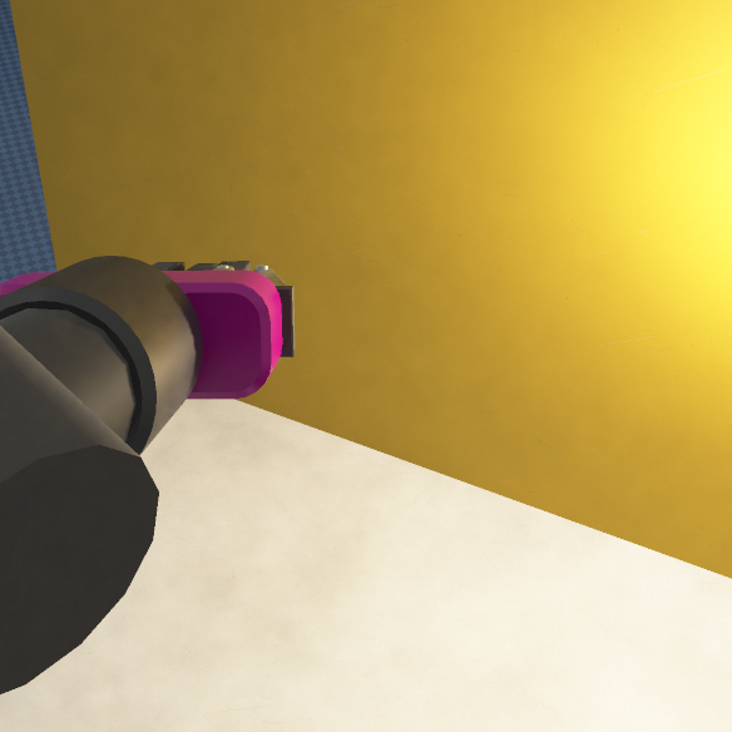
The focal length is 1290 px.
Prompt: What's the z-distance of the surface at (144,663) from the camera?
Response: 797 mm

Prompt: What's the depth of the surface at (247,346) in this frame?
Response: 380 mm

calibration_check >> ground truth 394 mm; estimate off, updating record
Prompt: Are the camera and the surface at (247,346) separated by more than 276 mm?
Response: yes

